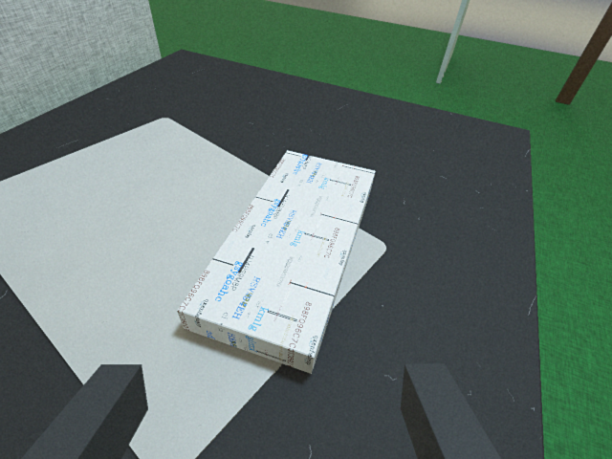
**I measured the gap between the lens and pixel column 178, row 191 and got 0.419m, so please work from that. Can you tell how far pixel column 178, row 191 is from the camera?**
That's 0.419m.

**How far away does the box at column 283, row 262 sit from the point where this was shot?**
0.314m from the camera.

